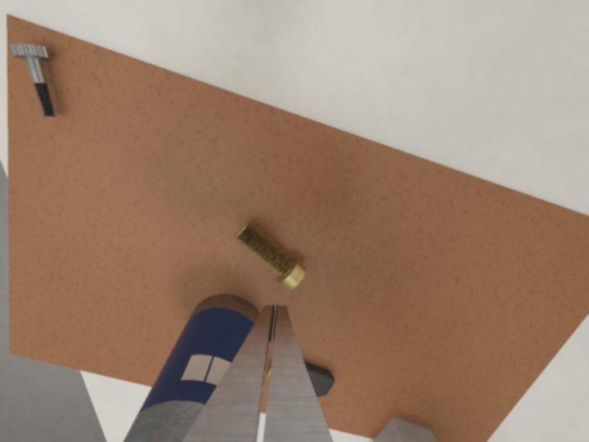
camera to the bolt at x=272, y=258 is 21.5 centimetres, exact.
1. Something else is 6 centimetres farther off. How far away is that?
27.5 centimetres
